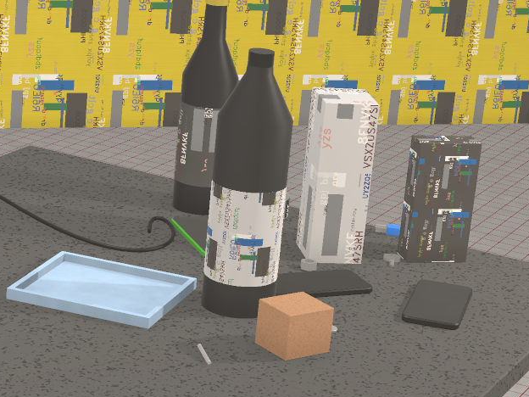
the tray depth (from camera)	228 cm
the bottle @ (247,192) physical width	9 cm
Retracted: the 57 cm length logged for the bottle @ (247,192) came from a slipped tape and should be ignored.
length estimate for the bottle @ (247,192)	32 cm
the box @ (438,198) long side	17 cm
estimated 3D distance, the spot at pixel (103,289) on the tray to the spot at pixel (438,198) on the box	48 cm
